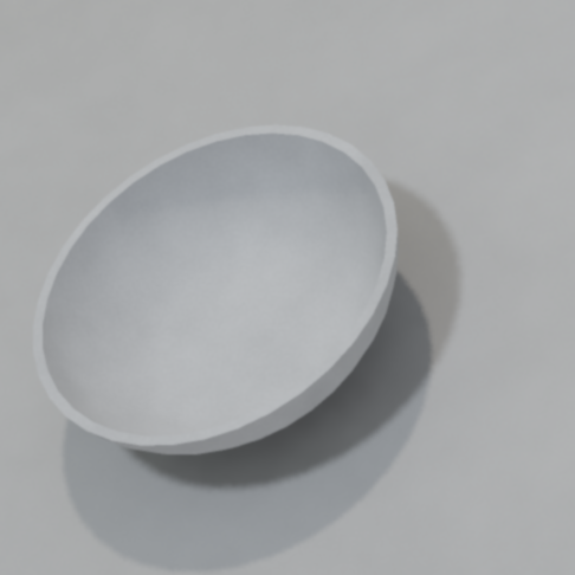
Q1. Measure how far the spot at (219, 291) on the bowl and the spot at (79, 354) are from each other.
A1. About 4.6cm apart.

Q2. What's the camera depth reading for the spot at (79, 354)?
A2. About 72.6cm.

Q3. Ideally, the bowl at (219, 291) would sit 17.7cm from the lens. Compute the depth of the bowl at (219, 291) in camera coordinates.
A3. It's about 74.1cm away.

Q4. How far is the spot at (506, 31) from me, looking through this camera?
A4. Estimated at 76.5cm.

